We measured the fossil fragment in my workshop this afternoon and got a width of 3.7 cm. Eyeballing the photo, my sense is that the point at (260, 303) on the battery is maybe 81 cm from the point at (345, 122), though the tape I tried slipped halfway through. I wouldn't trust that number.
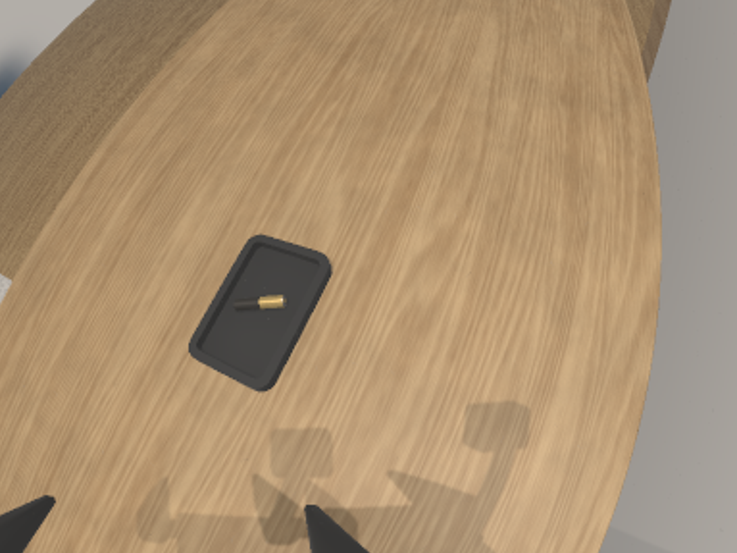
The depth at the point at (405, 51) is 50.5 cm.
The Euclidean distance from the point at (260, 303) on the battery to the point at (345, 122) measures 23.2 cm.
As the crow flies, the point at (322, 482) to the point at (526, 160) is 34.7 cm.
